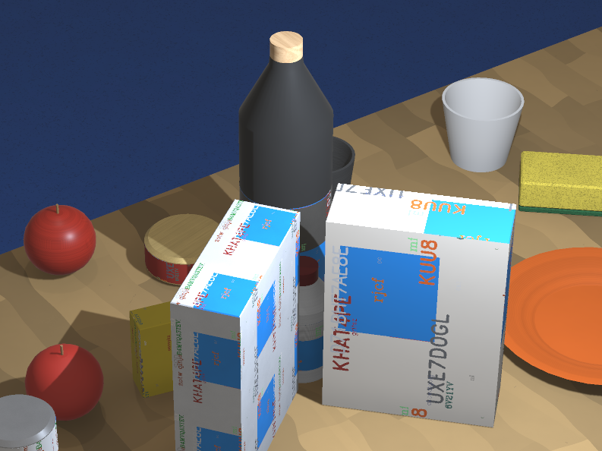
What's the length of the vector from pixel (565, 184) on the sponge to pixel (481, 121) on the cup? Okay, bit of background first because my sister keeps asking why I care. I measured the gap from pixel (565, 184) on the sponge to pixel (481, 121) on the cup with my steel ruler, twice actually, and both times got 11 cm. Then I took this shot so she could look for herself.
11 cm

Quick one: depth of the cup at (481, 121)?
approximately 201 cm

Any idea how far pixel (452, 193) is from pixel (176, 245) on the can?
approximately 32 cm

